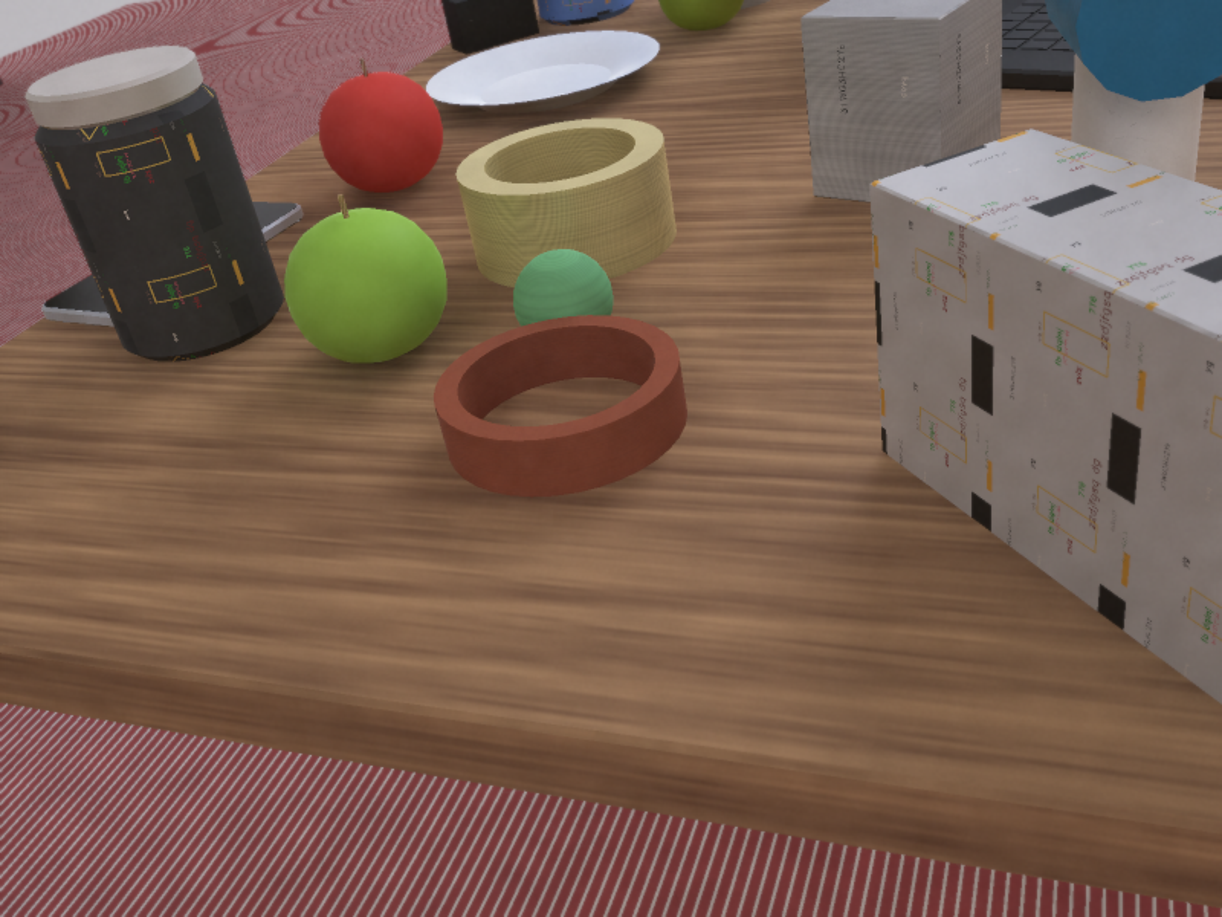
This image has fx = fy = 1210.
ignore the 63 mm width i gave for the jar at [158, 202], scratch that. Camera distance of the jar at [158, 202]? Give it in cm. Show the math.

Physical size ≈ 7.8 cm
Opposite edges: (75, 232), (243, 176)
Size in the image = sqrt((243 - 75)^2 + (232 - 176)^2) = 177 px
Distance from the camera = focal length * physical size / size in the image = 1210 * 7.8 / 177 = 53.3 cm
